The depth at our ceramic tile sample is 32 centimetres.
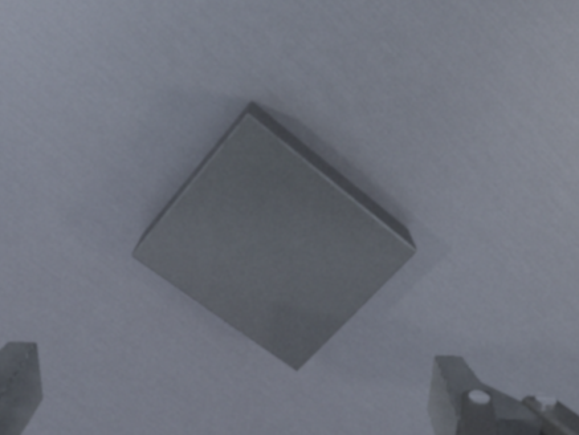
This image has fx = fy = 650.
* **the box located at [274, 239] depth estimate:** 24 centimetres.
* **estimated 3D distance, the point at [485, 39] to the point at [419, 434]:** 18 centimetres.
